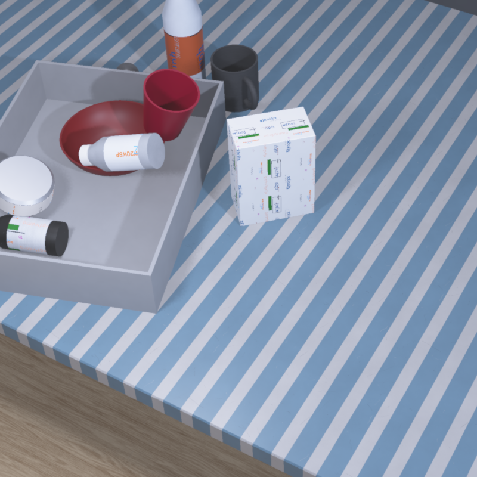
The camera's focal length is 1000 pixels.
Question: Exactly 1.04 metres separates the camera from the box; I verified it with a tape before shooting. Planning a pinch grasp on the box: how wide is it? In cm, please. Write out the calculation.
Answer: Depth ≈ 104.0 cm (your figure)
Opposite edges: (230, 173), (314, 159)
Span in the image = √((314 - 230)² + (173 - 159)²) = 85 px
True span = depth × span in the image / focal length = 104.0 × 85 / 1000 = 8.8 cm
